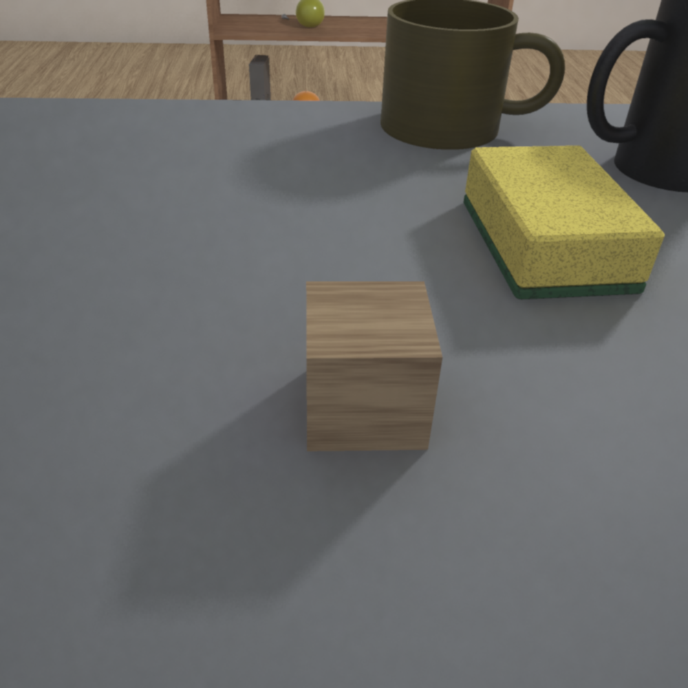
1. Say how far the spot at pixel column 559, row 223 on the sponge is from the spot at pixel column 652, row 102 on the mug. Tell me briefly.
About 15.3 centimetres.
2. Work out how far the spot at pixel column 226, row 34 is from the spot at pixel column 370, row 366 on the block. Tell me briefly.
Around 173.9 centimetres, point to point.
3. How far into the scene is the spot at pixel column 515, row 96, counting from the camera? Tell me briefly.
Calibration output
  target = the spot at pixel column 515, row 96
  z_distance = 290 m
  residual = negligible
290 m can't be right. It looks like about 288.5 centimetres.
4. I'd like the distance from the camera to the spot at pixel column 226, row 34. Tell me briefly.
Approximately 173.6 centimetres.
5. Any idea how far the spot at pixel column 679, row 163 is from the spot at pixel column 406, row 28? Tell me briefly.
Approximately 18.8 centimetres.
